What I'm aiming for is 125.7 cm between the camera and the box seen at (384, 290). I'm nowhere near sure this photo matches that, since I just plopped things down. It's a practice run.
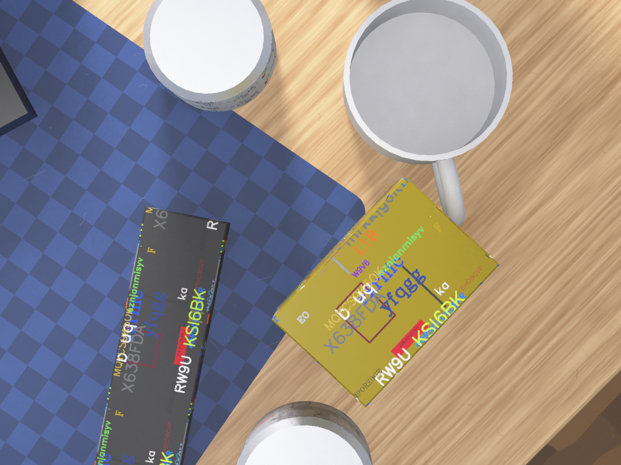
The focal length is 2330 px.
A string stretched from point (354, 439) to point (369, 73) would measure 22.1 cm.
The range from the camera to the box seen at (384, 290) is 114.4 cm.
